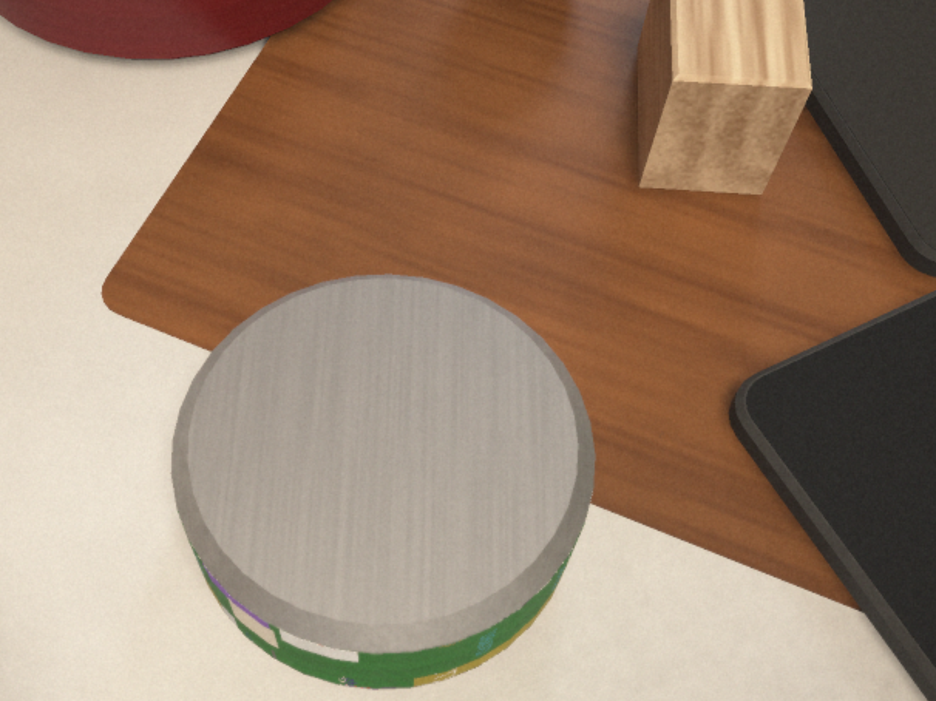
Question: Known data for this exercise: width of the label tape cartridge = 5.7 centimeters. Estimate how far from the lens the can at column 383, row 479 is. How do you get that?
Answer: Physical span ≈ 8.3 cm
Edge pixels: (185, 396), (567, 559)
Span in the image = sqrt((567 - 185)^2 + (559 - 396)^2) = 415 px
Focal length ≈ 1080 px
Distance from the camera = focal length * physical span / span in the image = 1080 * 8.3 / 415 = 21.6 cm
